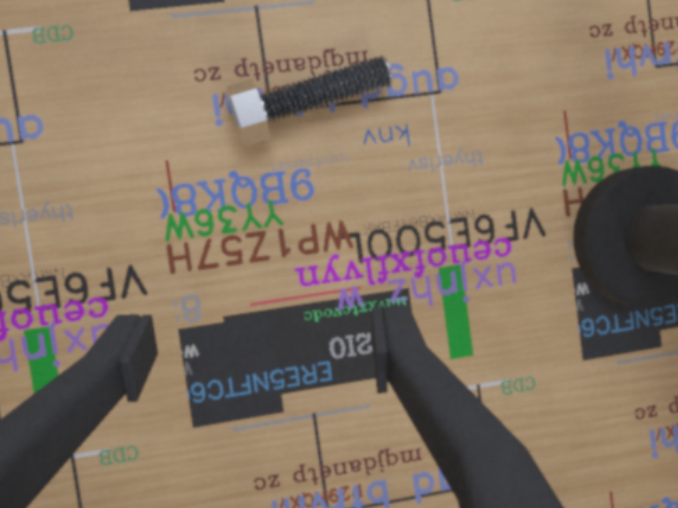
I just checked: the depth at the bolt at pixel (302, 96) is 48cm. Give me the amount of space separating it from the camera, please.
48cm

